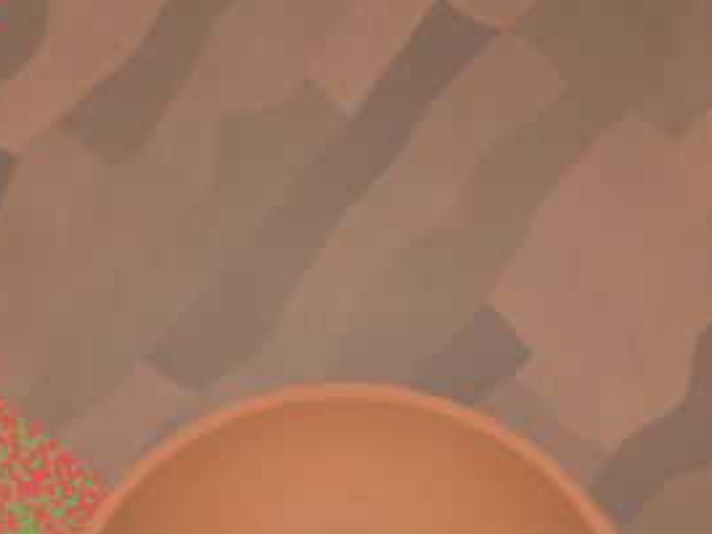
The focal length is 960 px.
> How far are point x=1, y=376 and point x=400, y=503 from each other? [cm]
10.3cm.
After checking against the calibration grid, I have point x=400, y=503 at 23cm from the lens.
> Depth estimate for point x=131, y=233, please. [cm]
23.7cm.
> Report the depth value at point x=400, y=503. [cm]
23cm.
